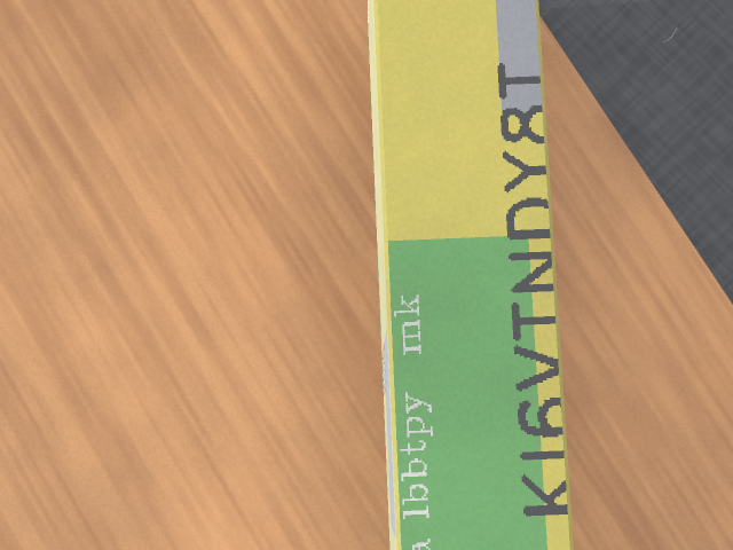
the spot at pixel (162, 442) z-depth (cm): 32.5
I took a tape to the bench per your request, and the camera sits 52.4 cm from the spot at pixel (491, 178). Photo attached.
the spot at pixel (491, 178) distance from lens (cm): 52.4
